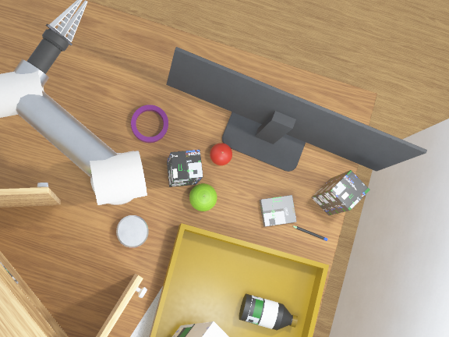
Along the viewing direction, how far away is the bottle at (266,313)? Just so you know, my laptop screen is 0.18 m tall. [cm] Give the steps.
Real size: about 15.2 cm
Edge pixels: (241, 306), (296, 321)
Apparent size = sqrt((296 - 241)^2 + (321 - 306)^2) = 57 px
Focal length: about 840 px
Depth = focal length * real size / apparent size = 840 * 15.2 / 57 = 224.0 cm
